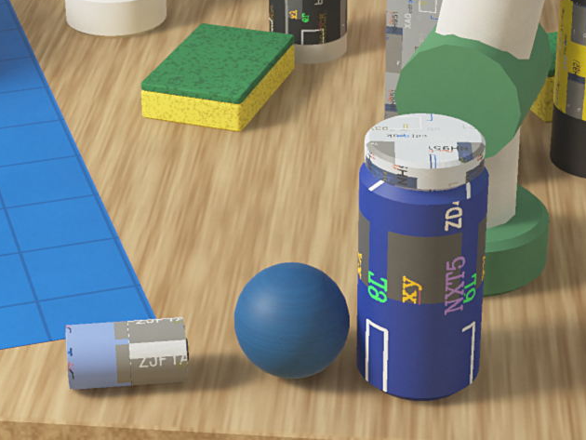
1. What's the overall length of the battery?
It's 2.4 inches long.
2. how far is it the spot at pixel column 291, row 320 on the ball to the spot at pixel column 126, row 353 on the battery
Around 3.4 inches.
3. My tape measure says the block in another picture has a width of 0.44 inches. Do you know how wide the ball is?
Around 2.3 inches across.
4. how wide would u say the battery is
That'd be about 1.3 inches.
